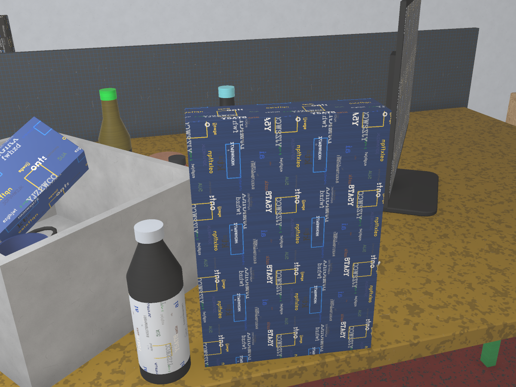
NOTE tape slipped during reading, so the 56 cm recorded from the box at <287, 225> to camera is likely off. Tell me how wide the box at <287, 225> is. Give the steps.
Depth ≈ 53.4 cm
Edges: (194, 237), (381, 226)
Span in the image = √((381 - 194)² + (237 - 226)²) = 187 px
Focal length ≈ 500 px
Actual span = depth × span in the image / focal length = 53.4 × 187 / 500 = 20.0 cm
